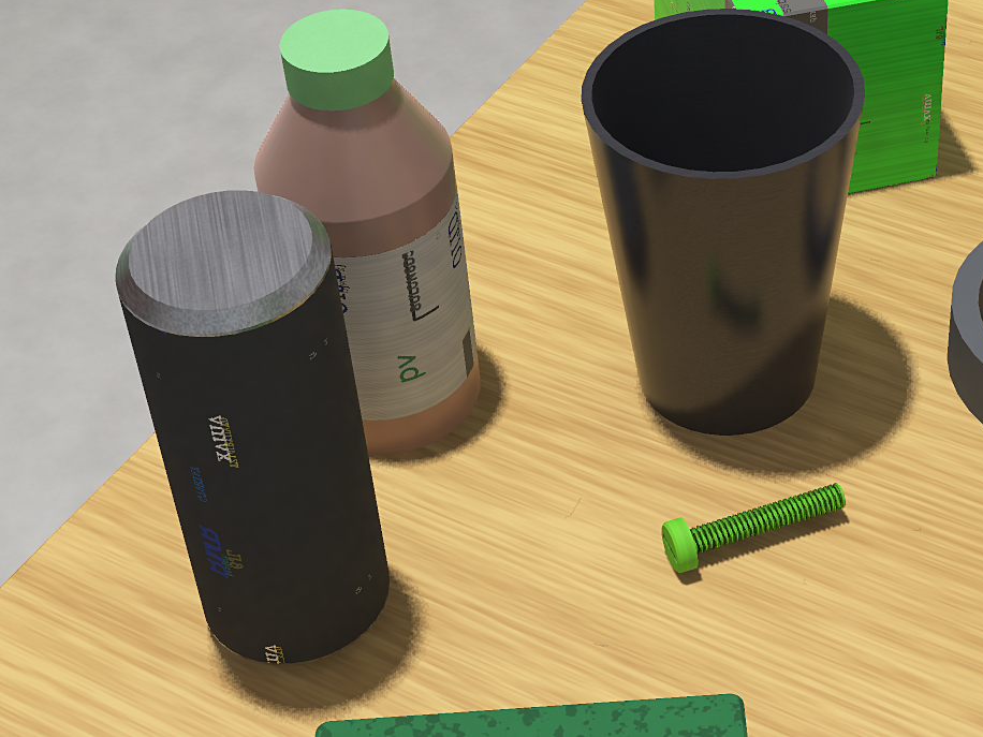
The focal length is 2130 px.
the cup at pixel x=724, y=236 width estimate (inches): 3
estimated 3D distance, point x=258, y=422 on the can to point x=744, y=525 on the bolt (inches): 6
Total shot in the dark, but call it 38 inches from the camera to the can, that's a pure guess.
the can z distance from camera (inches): 21
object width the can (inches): 2
